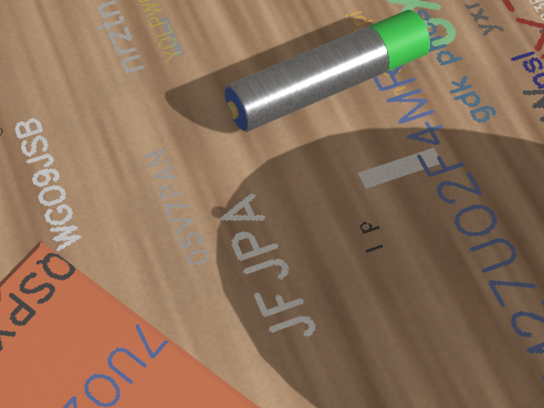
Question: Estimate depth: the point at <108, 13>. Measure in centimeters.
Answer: Approximately 23.3 cm.

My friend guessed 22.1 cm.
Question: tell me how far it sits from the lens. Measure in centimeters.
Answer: About 23.3 cm from the camera.

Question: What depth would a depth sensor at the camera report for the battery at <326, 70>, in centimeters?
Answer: About 21.8 cm.

